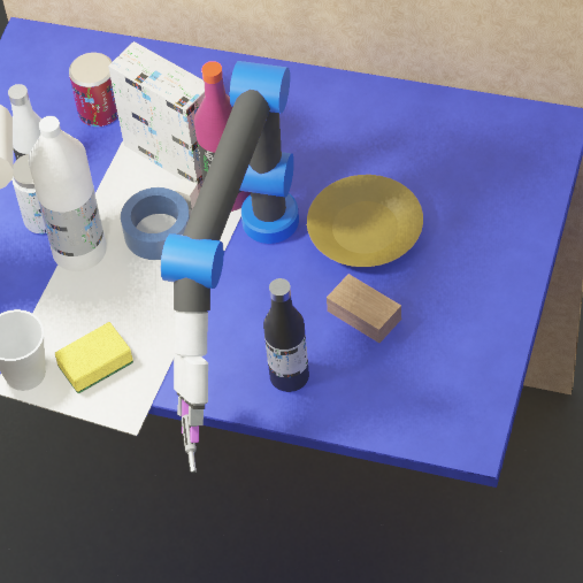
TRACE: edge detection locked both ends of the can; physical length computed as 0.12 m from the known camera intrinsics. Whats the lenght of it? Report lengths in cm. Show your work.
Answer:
Physical size: about 12.0 cm (as stated)
So the length is 12.0 cm.
